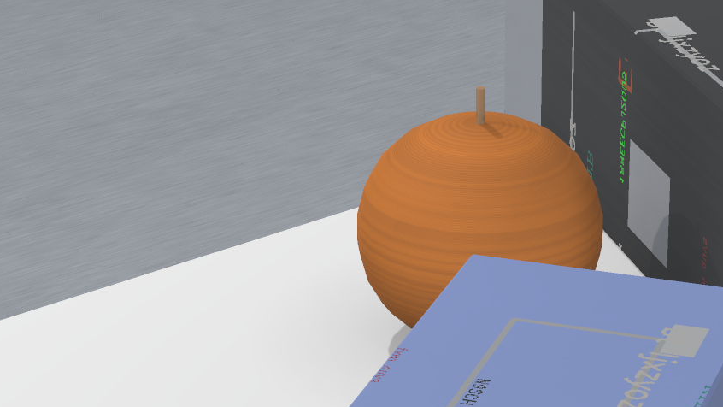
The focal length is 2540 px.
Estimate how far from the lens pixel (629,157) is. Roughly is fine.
It's 0.76 m away.
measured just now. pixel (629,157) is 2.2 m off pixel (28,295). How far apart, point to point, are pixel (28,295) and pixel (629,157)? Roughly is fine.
Based on your figure, 2.2 m.
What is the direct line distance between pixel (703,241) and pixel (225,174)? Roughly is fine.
I get 2.56 m.
